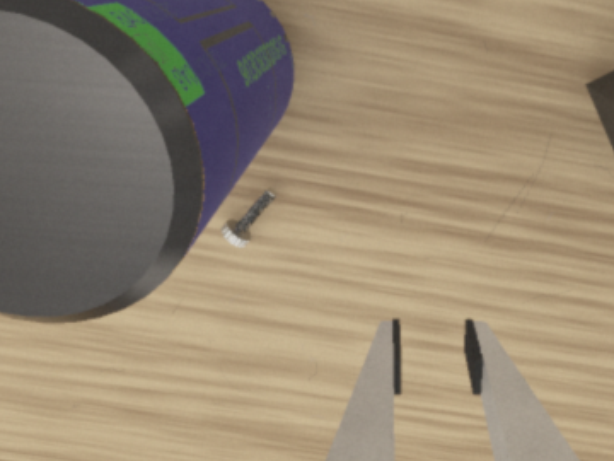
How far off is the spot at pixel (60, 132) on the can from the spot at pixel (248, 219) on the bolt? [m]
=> roughly 0.132 m
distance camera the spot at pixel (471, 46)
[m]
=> roughly 0.211 m
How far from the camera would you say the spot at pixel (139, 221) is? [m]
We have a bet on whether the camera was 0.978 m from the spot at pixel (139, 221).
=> roughly 0.118 m
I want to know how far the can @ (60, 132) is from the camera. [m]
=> roughly 0.112 m
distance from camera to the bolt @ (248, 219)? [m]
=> roughly 0.242 m
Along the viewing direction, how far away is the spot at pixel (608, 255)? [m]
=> roughly 0.237 m
